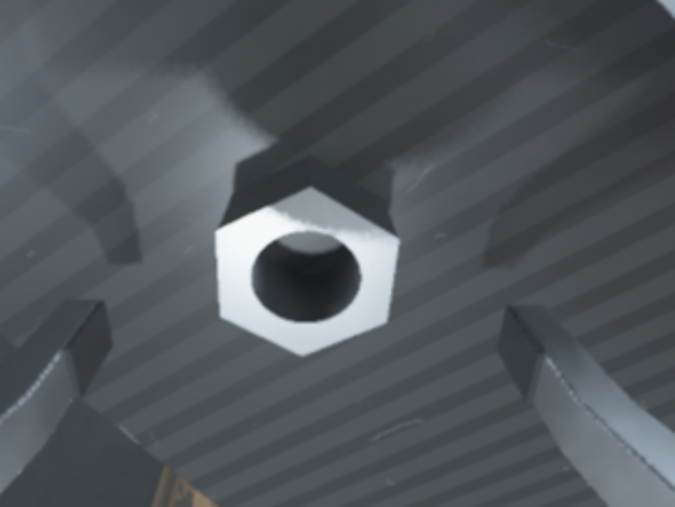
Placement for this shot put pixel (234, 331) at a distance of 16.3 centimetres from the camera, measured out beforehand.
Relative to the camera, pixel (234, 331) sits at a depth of 16.3 centimetres.
